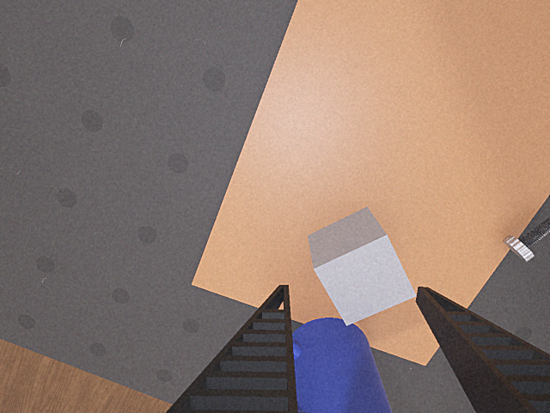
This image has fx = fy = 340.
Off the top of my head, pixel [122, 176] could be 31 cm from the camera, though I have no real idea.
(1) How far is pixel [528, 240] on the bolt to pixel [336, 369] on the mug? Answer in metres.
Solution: 0.153
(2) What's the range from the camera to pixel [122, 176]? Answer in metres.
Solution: 0.23
